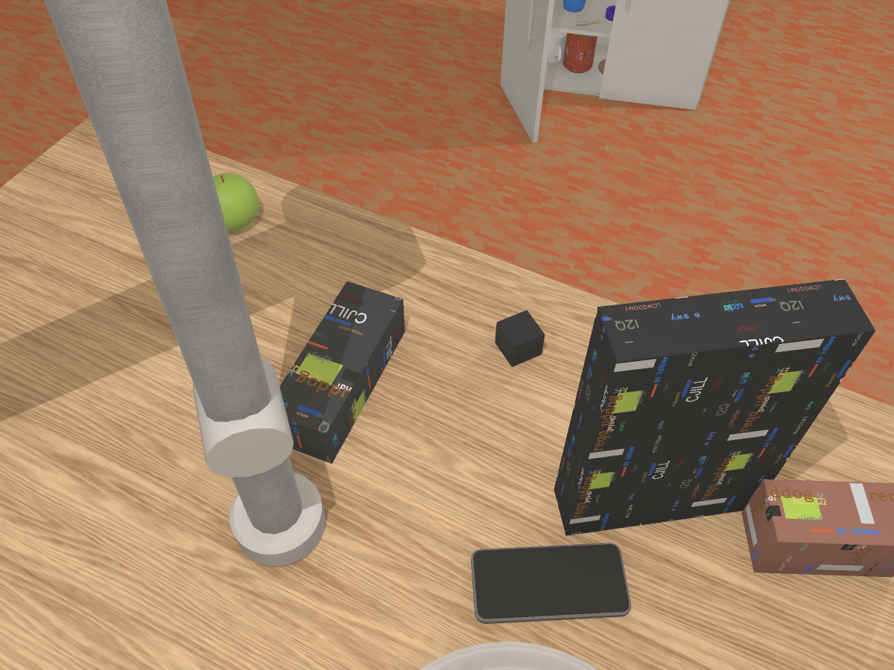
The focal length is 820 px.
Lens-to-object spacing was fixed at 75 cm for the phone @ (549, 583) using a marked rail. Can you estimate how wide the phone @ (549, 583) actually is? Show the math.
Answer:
Distance from the camera: about 75.0 cm, as given
Edges: (548, 546), (552, 619)
Size in the image = sqrt((552 - 548)^2 + (619 - 546)^2) = 73 px
Real size = distance from the camera * size in the image / focal length = 75.0 * 73 / 820 = 6.7 cm
